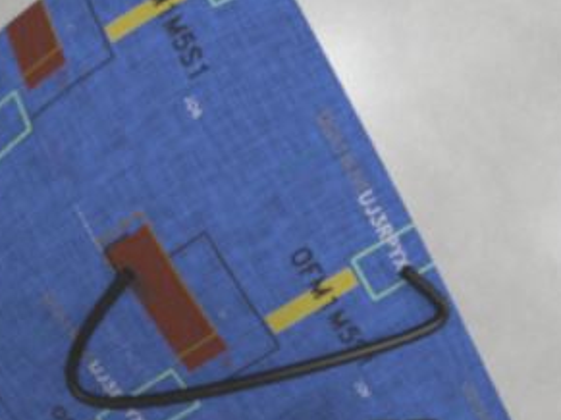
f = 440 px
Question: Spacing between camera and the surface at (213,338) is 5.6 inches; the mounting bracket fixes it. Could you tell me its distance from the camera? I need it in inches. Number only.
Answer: 5.6

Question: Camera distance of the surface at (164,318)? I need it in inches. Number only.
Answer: 5.6

